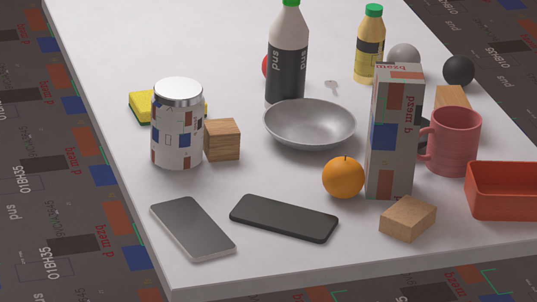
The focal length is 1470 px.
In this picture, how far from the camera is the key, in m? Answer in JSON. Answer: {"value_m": 2.53}
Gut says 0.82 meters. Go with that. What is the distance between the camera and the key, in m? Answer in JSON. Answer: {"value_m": 2.53}
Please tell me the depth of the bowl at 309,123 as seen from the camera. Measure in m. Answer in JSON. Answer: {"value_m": 2.41}
